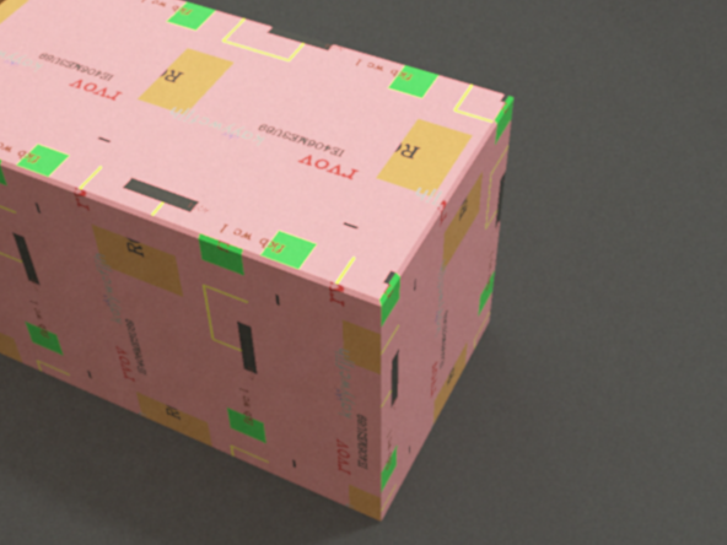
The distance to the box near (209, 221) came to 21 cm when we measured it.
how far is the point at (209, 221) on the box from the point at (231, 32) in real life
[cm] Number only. 6
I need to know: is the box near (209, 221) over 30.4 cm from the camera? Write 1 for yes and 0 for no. 0
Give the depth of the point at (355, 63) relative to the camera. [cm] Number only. 24.2
